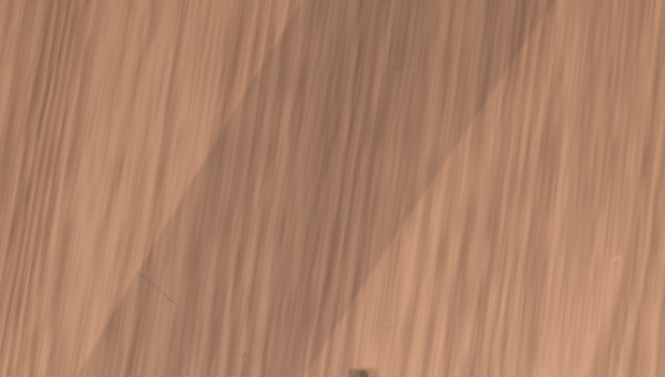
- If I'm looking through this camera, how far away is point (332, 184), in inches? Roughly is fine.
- Approximately 18 in
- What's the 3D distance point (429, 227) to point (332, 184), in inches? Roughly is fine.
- Approximately 2 in
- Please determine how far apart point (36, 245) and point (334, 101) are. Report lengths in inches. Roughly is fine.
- Approximately 6 in
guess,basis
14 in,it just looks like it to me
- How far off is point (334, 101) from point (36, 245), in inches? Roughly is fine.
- Approximately 6 in
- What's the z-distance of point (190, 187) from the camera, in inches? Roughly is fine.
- Approximately 19 in
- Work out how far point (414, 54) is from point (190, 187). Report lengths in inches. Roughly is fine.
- Approximately 5 in
